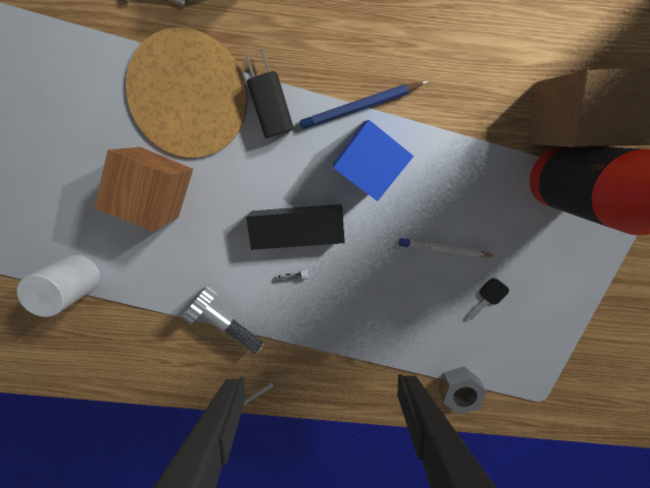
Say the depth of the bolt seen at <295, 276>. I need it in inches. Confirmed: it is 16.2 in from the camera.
16.2 in.
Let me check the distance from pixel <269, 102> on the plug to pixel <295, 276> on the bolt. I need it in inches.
About 7.3 in.
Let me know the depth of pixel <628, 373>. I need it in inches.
About 18 in.
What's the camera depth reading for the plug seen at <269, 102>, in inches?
About 13.4 in.
